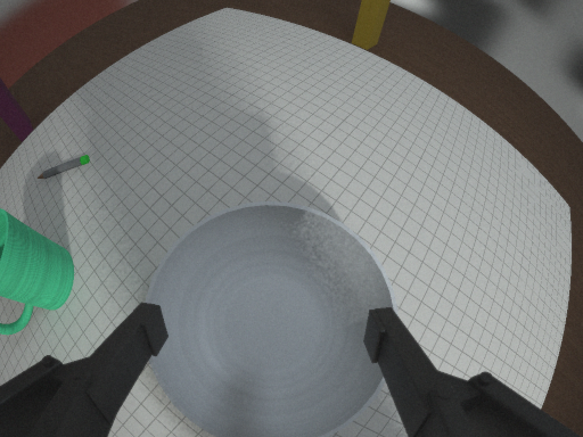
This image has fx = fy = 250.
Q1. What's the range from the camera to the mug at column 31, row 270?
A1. It's 12.1 cm away.

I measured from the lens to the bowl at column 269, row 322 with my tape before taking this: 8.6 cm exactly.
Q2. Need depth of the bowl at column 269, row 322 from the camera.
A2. Using the given value, 8.6 cm.

